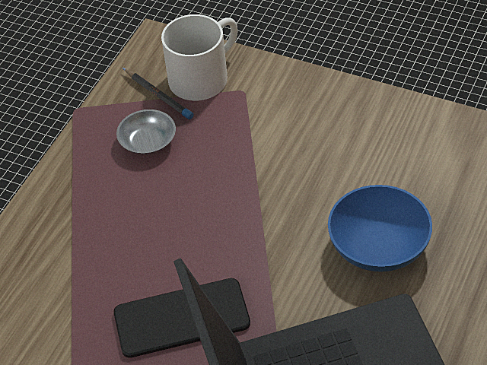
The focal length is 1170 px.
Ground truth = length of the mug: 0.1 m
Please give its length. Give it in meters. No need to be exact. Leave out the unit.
0.1

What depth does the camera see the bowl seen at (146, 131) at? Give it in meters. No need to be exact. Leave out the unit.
1.4

